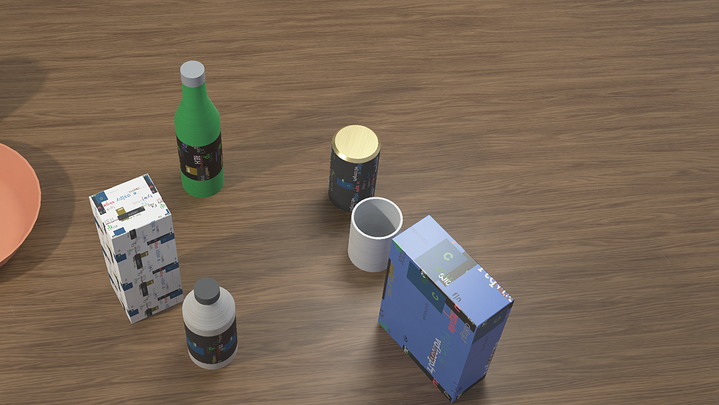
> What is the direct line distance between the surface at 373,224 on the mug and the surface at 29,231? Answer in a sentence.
A straight line from the surface at 373,224 on the mug to the surface at 29,231 would be 0.458 metres long.
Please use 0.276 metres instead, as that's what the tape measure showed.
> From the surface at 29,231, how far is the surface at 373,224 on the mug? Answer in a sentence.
The straight-line distance between the surface at 373,224 on the mug and the surface at 29,231 is 0.276 metres.
